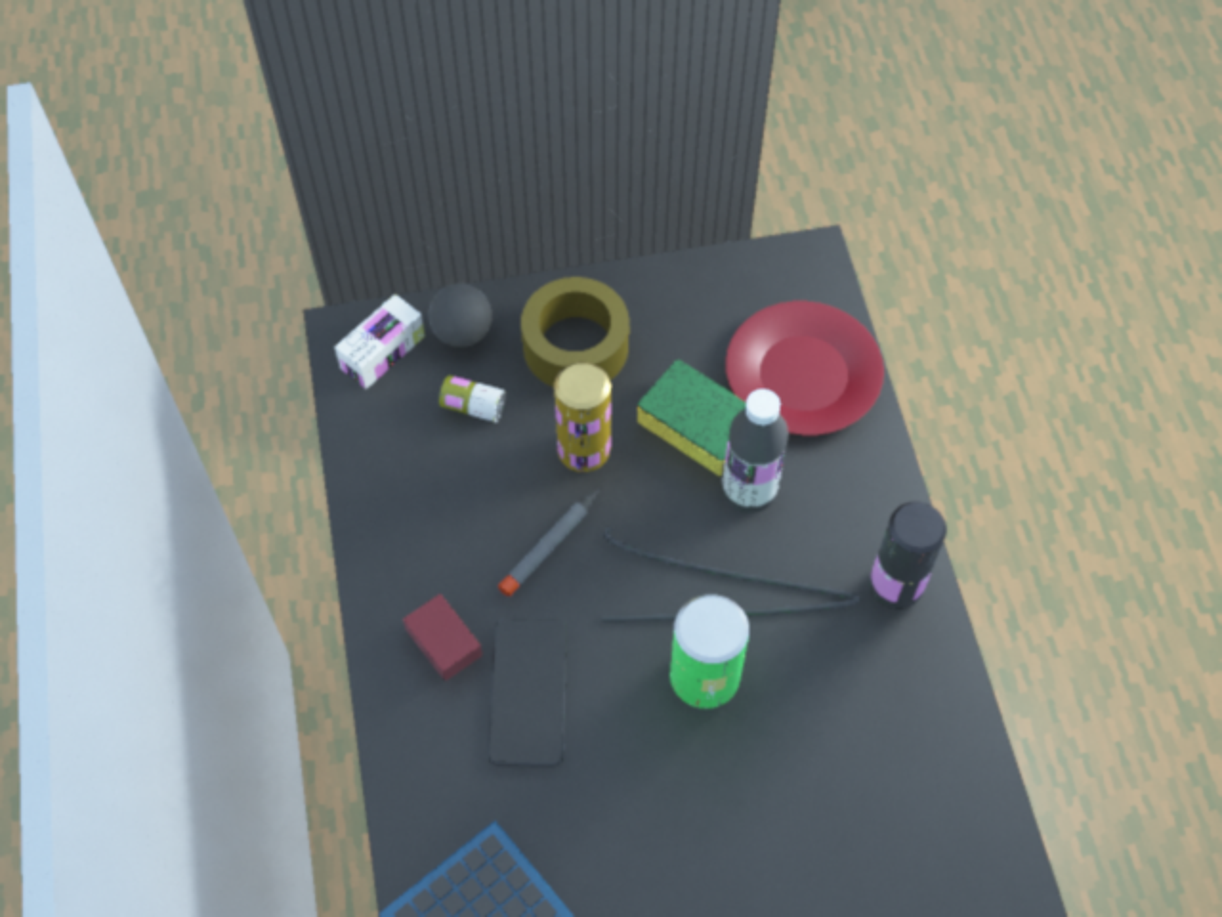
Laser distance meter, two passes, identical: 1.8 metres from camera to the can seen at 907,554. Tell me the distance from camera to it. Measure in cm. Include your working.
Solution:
Depth = 180.0 cm (as stated)
So the depth is 180.0 cm.
